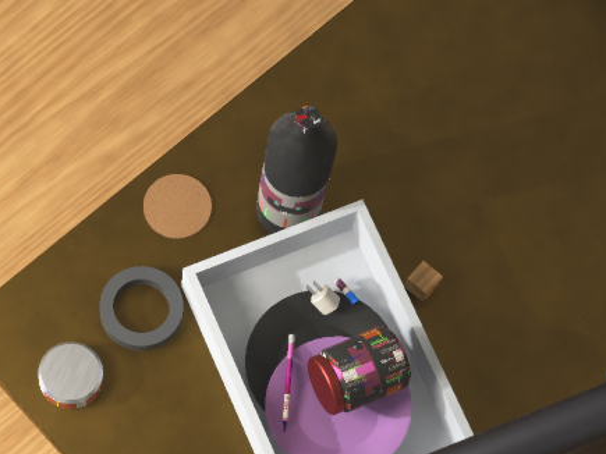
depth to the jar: 2.36 m
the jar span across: 0.09 m
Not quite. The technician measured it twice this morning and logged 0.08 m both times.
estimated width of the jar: 0.08 m
